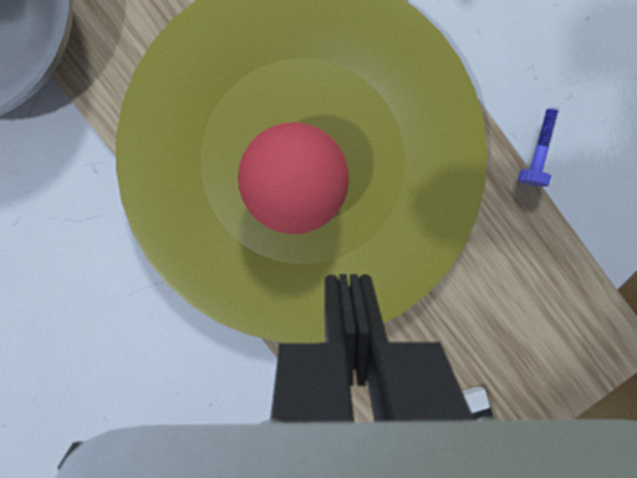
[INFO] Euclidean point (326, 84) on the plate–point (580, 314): 0.24 m
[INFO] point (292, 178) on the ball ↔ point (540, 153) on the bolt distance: 0.17 m
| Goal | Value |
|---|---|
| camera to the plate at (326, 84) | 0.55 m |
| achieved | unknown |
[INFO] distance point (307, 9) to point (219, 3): 0.05 m
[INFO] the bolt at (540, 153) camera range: 0.28 m
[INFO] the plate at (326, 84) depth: 0.28 m
